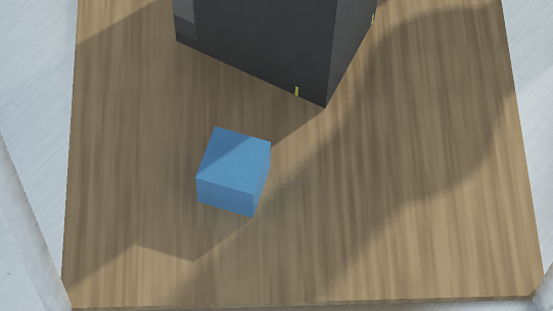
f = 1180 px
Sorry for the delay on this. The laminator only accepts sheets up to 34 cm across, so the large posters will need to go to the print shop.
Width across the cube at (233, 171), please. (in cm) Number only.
3.2

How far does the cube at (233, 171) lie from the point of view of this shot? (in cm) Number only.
58.6

